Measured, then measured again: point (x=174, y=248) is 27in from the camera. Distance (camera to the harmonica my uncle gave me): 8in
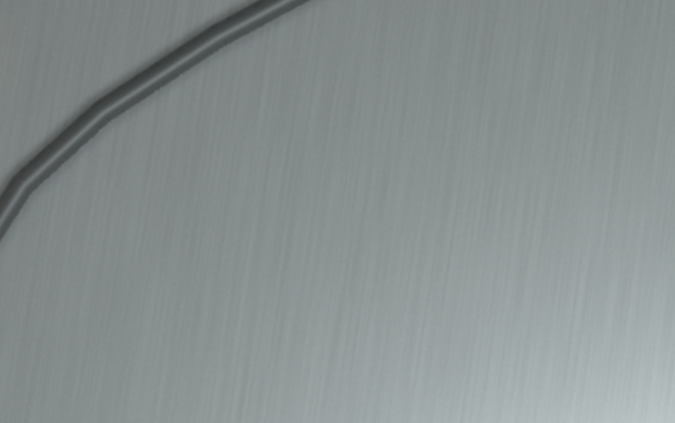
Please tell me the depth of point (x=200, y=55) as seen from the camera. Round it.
27in

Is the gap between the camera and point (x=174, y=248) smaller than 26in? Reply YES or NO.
NO

